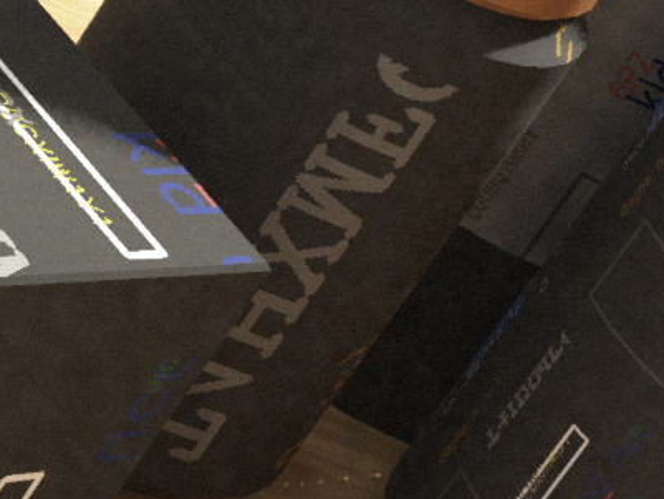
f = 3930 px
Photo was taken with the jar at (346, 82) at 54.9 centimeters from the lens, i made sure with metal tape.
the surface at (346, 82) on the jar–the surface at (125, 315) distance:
6.4 centimeters
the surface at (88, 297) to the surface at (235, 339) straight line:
8.1 centimeters
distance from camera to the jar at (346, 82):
54.9 centimeters
